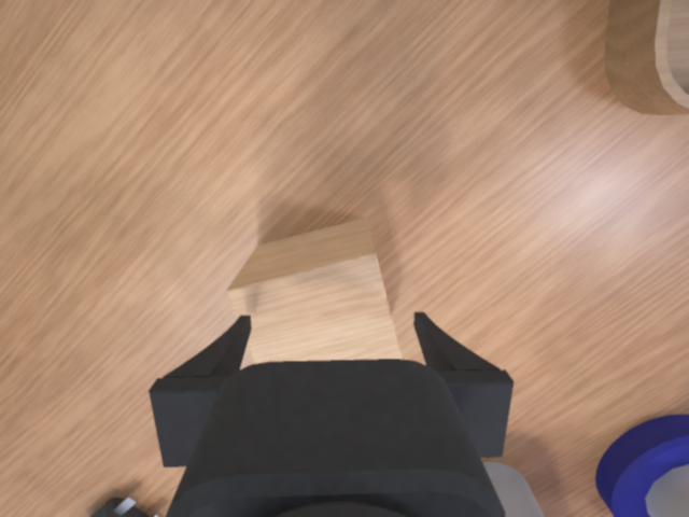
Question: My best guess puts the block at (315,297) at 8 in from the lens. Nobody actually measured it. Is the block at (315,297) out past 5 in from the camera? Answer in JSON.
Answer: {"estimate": true}

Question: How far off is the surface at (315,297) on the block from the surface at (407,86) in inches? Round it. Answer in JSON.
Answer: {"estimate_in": 4}

